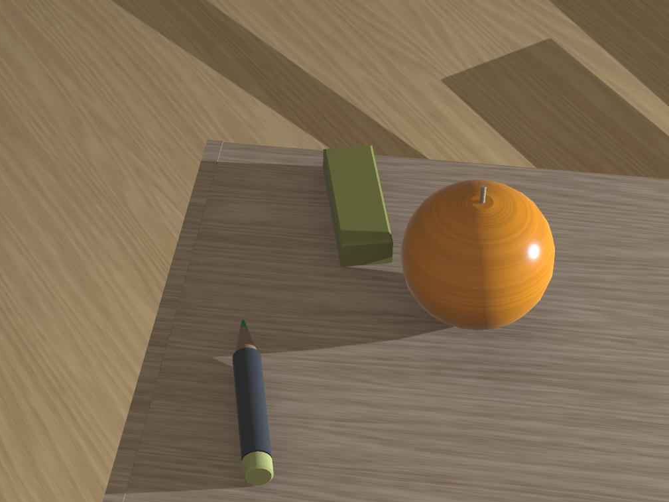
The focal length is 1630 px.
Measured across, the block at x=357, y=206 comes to 3 centimetres.
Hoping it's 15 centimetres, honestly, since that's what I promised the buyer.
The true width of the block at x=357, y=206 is 3 centimetres.
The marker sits 78.1 centimetres from the camera.
